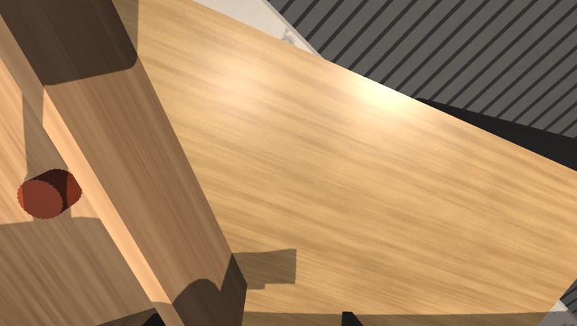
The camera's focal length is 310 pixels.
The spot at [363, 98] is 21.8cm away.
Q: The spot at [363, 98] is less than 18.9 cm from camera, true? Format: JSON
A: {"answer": false}
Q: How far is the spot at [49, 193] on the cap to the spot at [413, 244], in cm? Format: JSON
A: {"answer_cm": 27.6}
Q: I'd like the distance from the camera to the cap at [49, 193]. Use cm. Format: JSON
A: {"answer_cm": 20.6}
